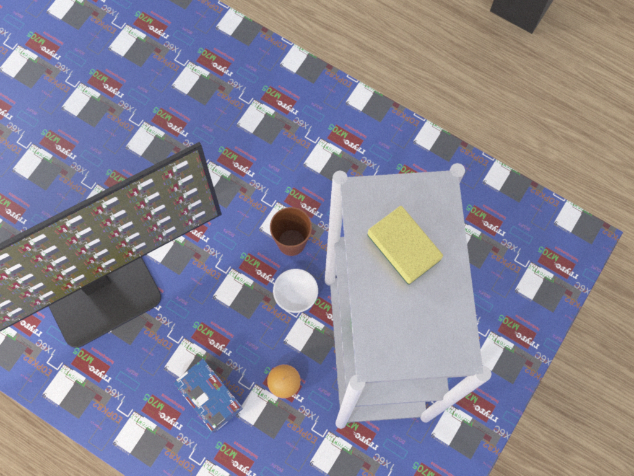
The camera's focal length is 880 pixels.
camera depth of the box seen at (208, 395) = 1.8 meters
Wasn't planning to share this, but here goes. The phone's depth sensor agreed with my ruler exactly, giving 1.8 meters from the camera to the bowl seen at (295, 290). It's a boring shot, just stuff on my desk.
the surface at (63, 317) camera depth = 1.8 meters
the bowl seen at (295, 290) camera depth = 1.8 meters
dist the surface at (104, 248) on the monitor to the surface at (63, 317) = 0.3 meters
